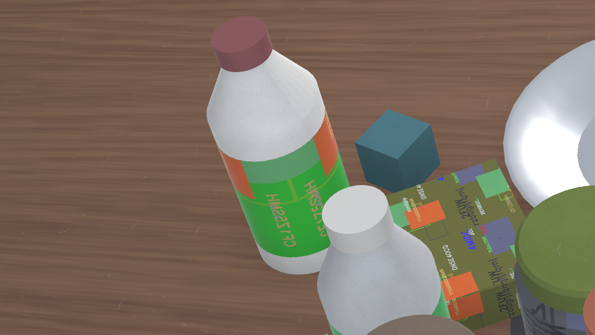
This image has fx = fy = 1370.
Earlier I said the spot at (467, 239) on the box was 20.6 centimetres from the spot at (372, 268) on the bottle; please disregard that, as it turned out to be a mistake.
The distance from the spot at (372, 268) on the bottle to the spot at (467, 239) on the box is 13.7 centimetres.
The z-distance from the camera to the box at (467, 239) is 73.4 centimetres.
